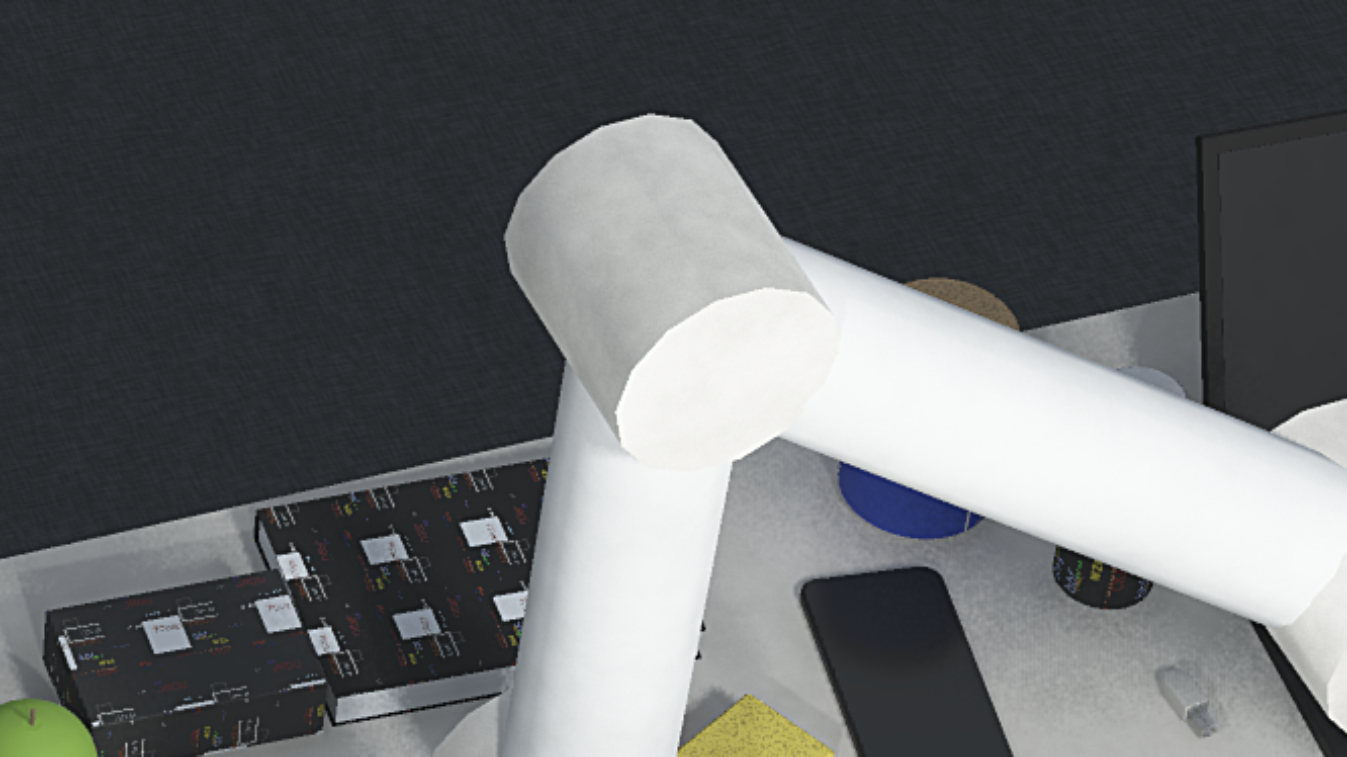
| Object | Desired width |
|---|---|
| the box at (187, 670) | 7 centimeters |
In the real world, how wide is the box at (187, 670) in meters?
0.09
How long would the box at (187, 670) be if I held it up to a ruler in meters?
0.13
